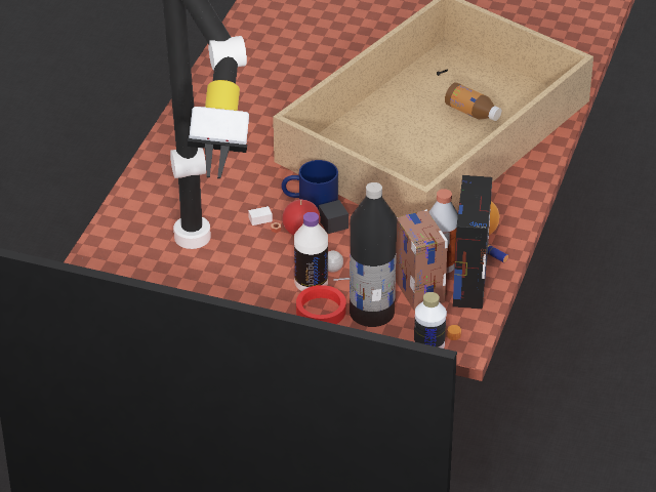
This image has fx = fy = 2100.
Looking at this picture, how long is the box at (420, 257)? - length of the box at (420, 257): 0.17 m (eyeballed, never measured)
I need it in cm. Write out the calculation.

Distance from the camera ~ 406.8 cm
Endpoints: (420, 303), (422, 211)
Apparent size = sqrt((422 - 420)**2 + (303 - 211)**2) = 92 px
Physical size = distance from the camera * apparent size / focal length = 406.8 * 92 / 2100 = 17.8 cm
